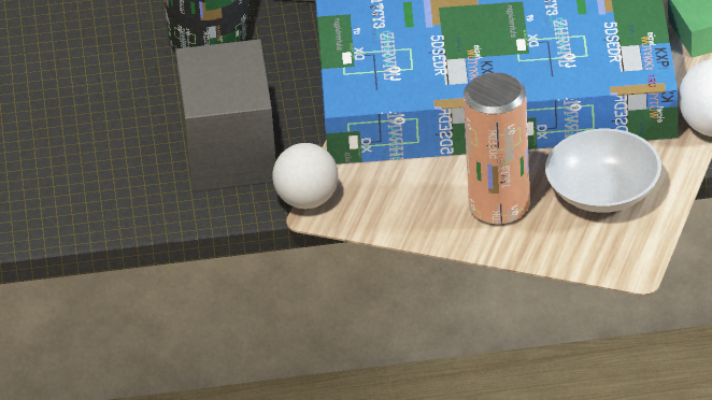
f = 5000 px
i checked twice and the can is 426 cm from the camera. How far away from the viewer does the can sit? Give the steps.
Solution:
Depth ≈ 426.0 cm, as given
No estimate is needed, so the answer is 426.0 cm.
